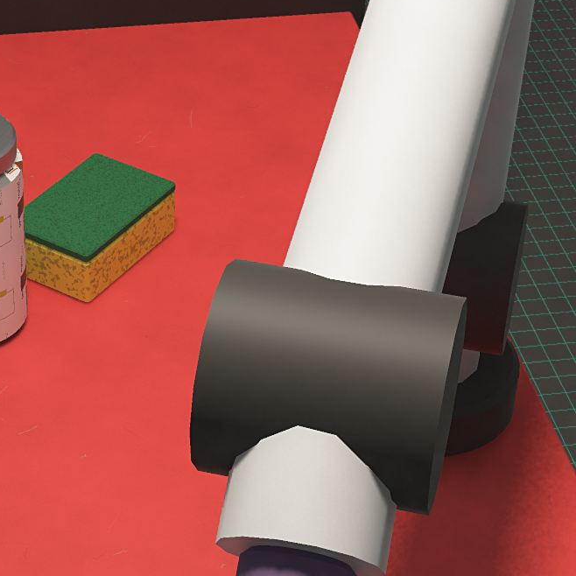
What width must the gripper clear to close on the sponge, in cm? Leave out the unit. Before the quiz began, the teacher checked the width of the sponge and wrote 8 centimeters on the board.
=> 8
